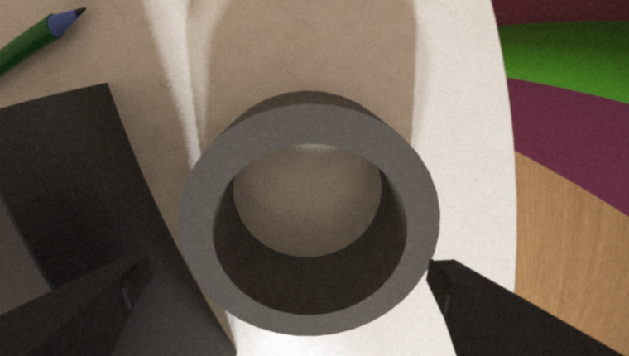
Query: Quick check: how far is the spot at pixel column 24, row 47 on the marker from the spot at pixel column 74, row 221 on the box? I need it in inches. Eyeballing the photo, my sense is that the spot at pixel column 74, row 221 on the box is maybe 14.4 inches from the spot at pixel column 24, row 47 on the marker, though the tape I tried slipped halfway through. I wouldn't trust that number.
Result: 4.2
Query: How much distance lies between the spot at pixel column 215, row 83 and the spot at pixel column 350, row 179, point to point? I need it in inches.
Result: 3.2
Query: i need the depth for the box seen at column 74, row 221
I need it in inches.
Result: 4.2
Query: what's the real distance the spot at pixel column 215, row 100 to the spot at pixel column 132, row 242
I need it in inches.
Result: 3
